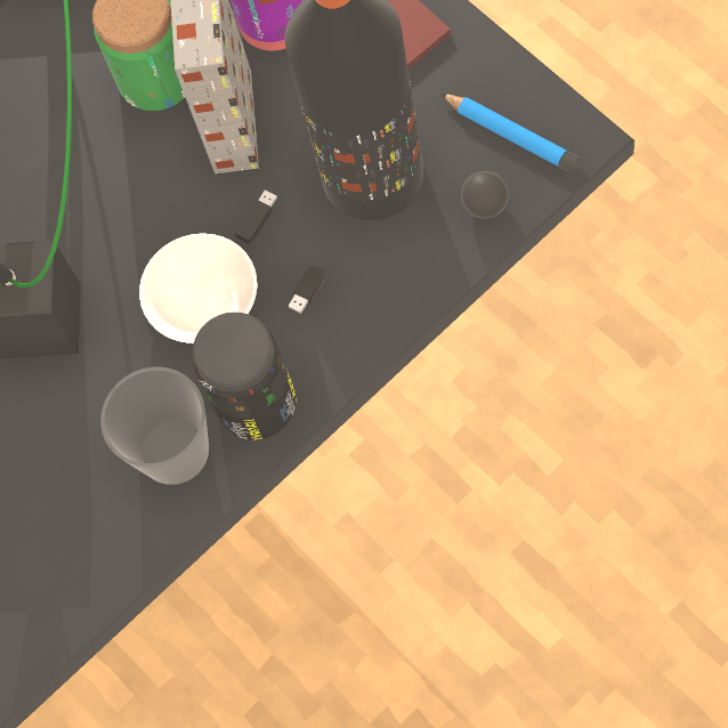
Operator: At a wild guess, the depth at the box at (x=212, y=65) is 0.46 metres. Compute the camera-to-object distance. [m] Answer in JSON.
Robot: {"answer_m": 1.46}
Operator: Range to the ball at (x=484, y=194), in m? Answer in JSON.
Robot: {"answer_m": 1.55}
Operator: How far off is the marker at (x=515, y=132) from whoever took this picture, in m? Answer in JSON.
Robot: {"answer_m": 1.6}
